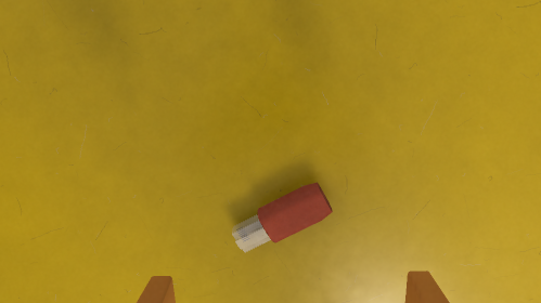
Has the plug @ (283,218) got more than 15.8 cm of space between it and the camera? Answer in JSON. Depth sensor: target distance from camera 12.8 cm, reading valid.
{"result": false}
